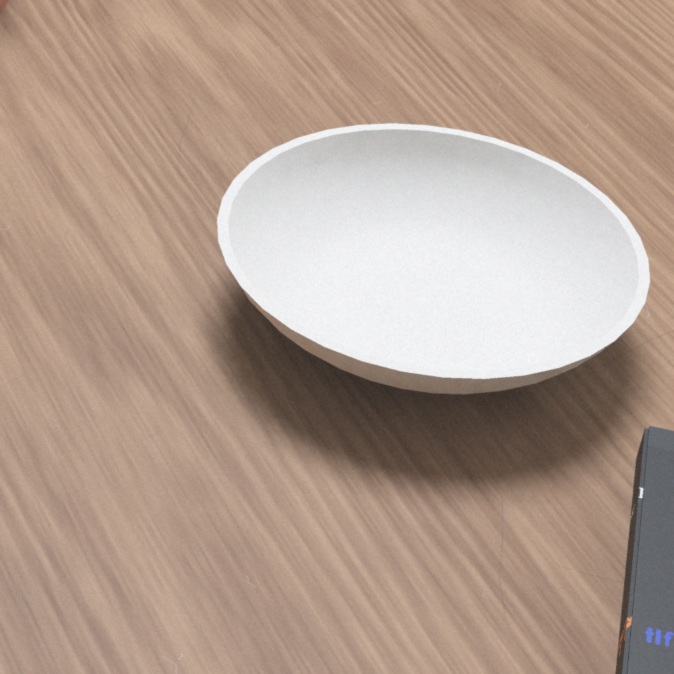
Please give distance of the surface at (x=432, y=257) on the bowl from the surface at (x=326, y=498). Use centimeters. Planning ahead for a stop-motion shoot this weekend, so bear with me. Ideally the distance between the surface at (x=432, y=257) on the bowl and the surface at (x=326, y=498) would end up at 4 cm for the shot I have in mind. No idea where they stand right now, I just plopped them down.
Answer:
11
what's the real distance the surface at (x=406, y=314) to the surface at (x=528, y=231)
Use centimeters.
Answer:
5
